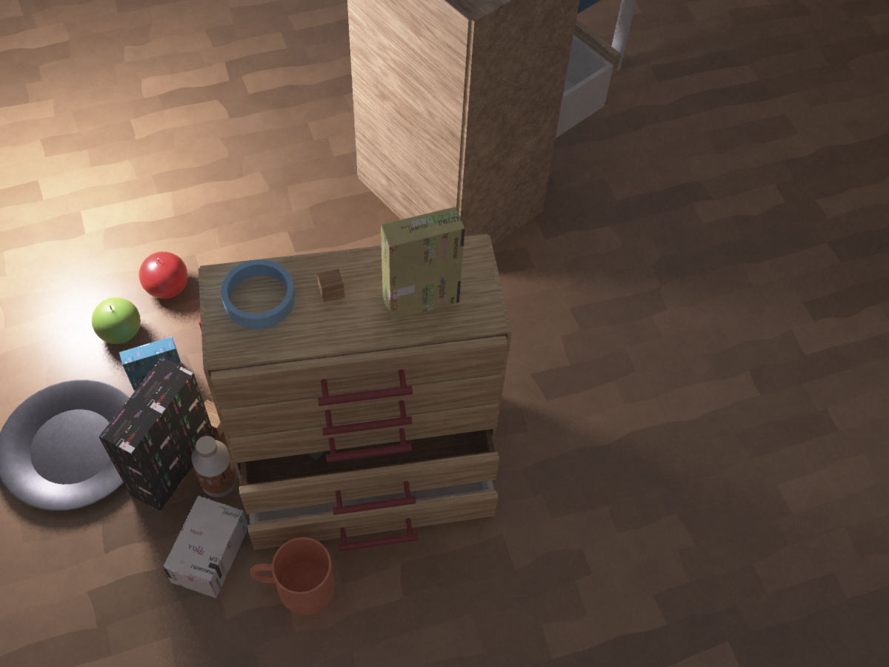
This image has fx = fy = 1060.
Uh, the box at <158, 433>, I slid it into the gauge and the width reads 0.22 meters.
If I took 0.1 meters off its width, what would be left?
0.12 meters.
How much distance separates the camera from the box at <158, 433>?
1.77 meters.
